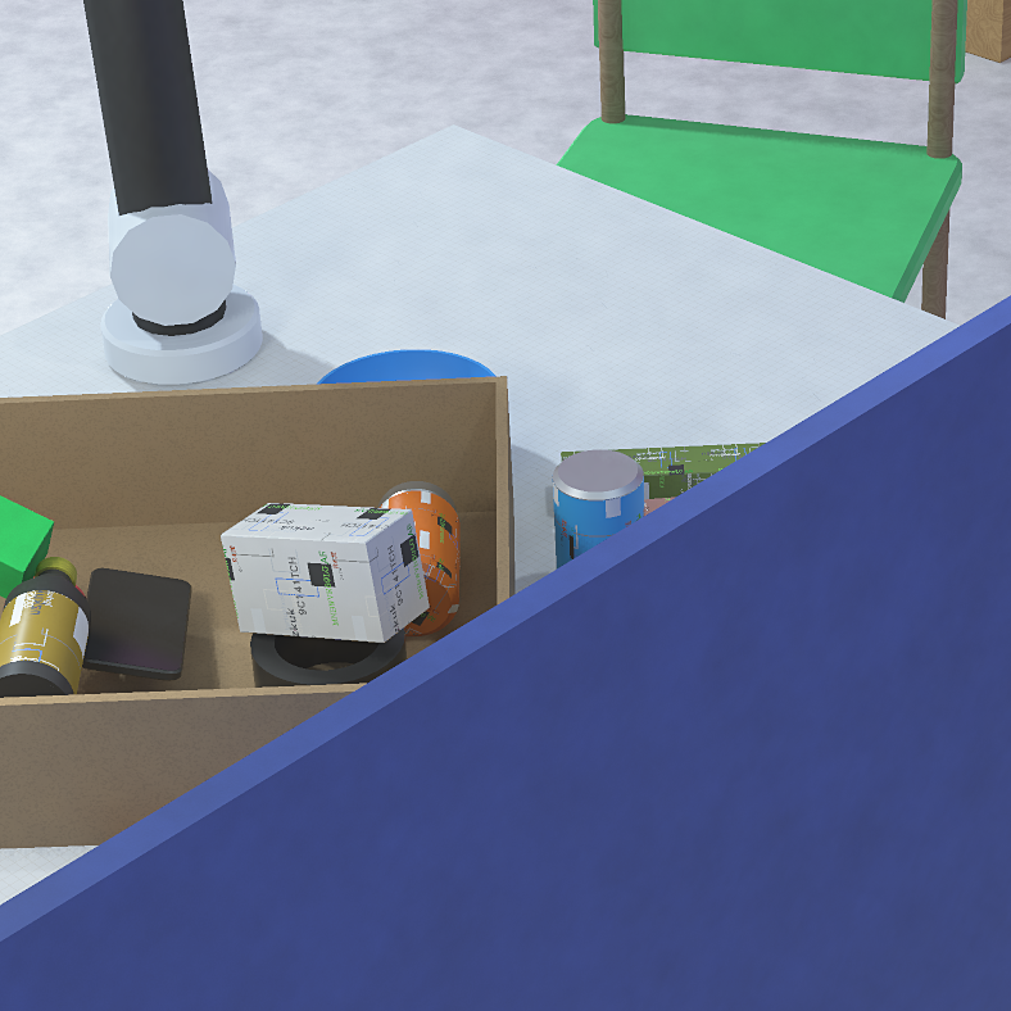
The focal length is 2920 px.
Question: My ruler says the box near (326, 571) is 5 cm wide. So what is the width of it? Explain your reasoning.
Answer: True span = 5.0 cm, as given
There's nothing to calculate: the width is 5.0 cm.
